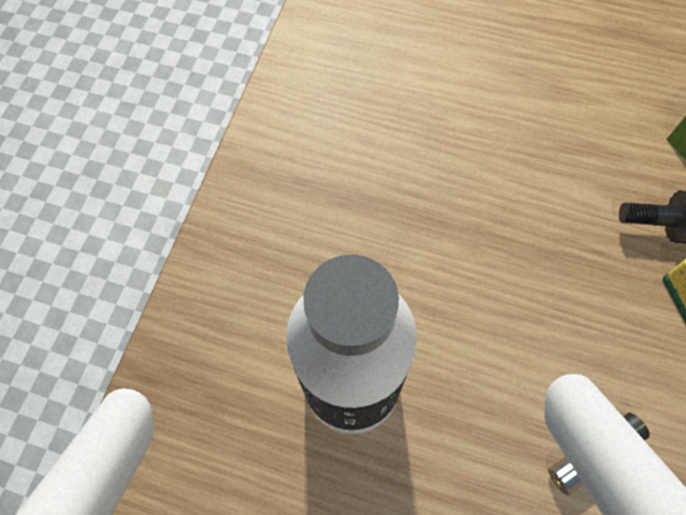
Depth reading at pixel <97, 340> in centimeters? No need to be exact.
102

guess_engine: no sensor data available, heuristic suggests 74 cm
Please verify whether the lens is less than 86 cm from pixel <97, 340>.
Nope

